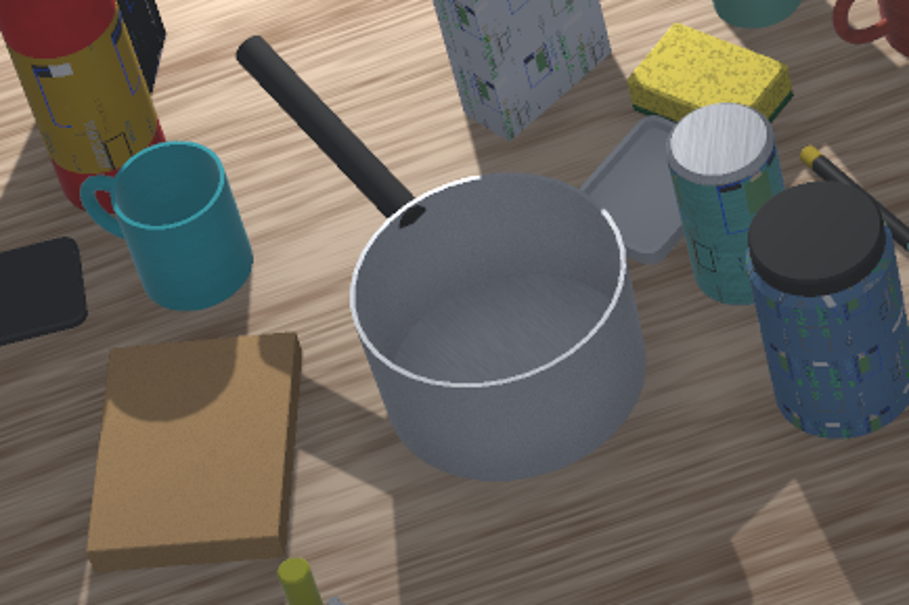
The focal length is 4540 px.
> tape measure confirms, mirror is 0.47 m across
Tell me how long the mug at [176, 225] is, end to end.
About 0.11 m
